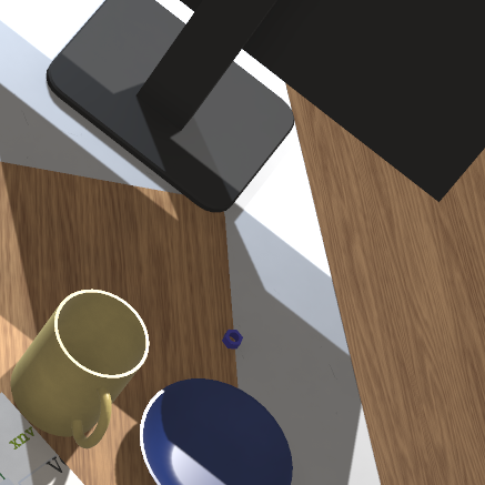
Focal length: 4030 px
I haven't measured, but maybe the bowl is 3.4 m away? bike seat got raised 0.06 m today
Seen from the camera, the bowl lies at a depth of 3.69 m.
